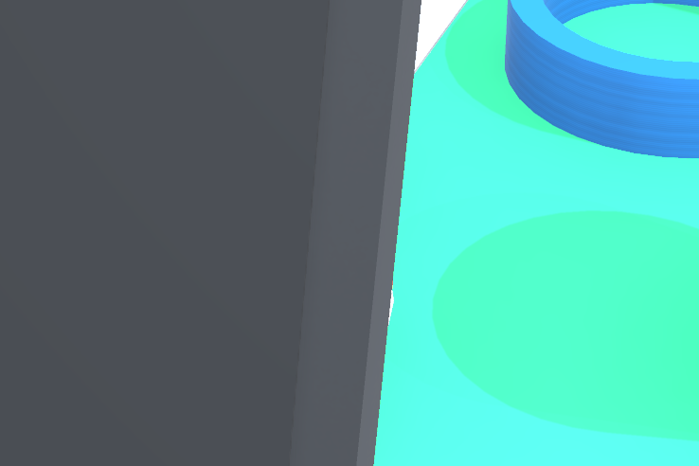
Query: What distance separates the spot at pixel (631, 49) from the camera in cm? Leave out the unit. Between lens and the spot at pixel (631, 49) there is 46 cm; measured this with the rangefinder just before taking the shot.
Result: 46
